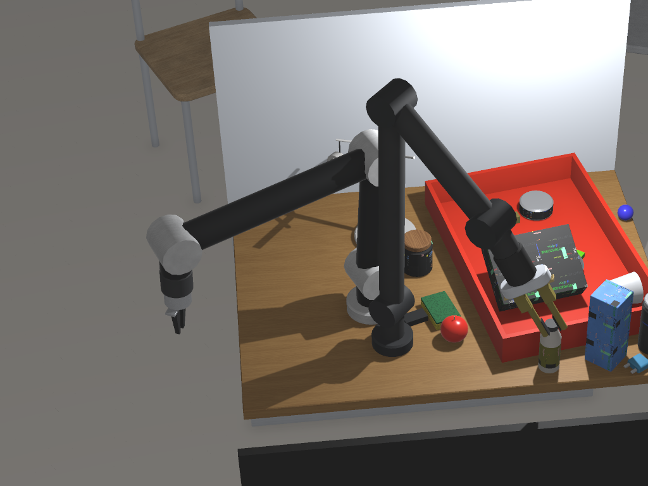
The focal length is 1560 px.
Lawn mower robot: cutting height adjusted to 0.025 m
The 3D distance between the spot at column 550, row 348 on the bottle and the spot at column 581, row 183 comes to 0.65 m.
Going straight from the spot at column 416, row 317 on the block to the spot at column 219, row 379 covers 1.29 m.
